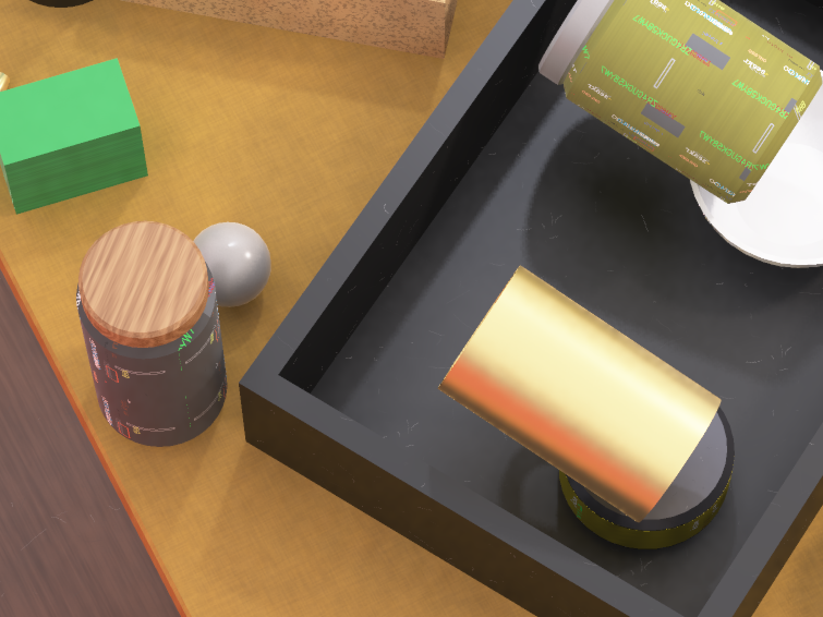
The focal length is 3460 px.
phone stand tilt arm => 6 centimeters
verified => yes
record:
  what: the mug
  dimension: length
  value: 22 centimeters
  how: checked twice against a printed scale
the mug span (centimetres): 22
